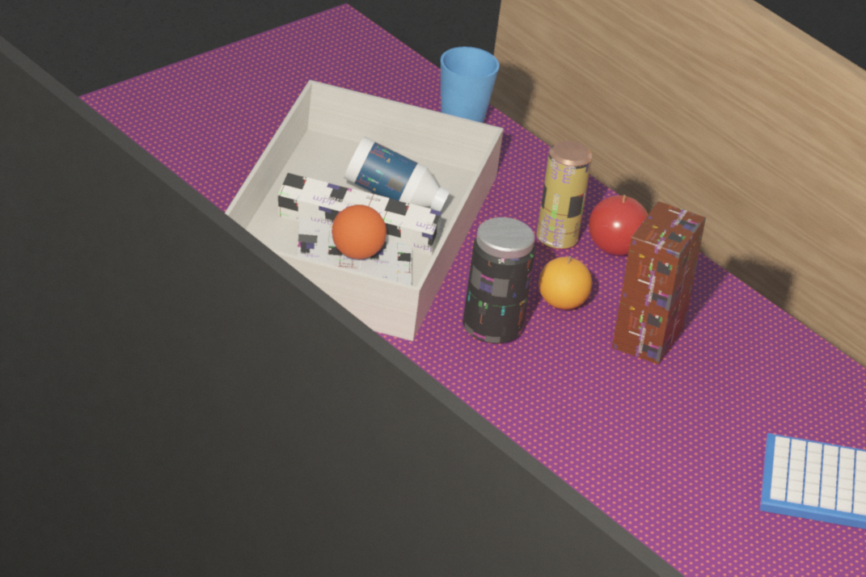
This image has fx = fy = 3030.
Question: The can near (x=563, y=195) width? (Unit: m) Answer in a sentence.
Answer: That'd be about 0.05 m.

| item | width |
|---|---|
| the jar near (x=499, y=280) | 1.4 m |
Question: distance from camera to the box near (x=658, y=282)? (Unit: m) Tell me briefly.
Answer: Estimated at 3.56 m.

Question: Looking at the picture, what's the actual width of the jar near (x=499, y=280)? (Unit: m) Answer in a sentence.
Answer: That 1.4 m doesn't fit this picture. I'd estimate 0.07 m.

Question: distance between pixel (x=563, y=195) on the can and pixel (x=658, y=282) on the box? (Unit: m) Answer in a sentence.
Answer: They're about 0.24 m apart.

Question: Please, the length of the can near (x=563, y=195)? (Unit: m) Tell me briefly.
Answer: 0.14 m end to end.

